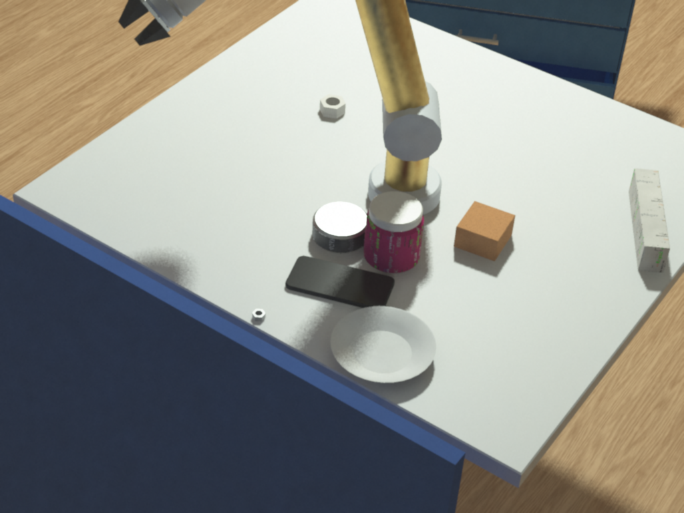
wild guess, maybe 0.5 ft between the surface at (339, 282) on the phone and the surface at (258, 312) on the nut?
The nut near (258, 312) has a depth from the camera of 5.9 ft.
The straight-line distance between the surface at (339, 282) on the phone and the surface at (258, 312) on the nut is 0.4 ft.
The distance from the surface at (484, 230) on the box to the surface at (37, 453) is 2.4 ft.
